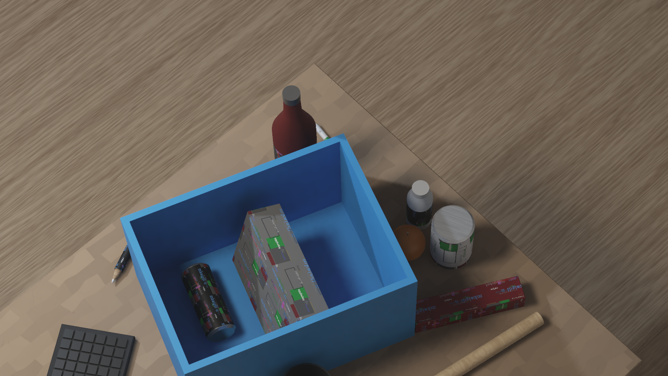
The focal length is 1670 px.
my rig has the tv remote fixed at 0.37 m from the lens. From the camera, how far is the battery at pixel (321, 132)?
3.05 m
